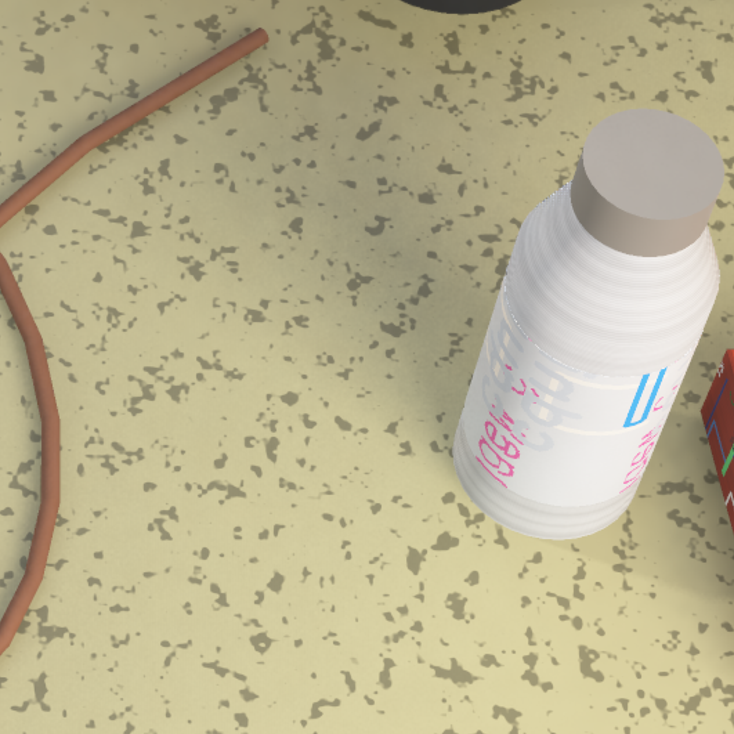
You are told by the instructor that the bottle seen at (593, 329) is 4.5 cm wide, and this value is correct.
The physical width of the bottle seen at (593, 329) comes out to 4.5 cm.
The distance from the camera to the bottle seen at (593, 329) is 68.4 cm.
